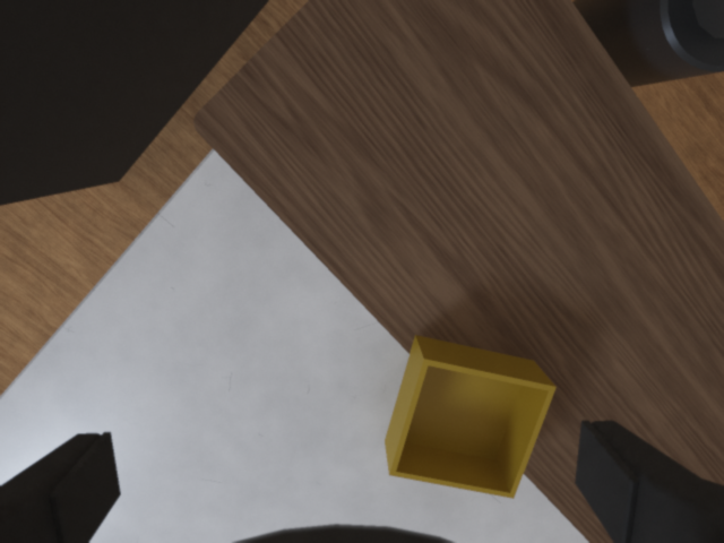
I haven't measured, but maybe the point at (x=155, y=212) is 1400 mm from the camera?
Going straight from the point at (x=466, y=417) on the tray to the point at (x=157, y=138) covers 996 mm.
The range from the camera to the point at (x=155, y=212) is 1161 mm.
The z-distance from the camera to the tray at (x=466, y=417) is 396 mm.
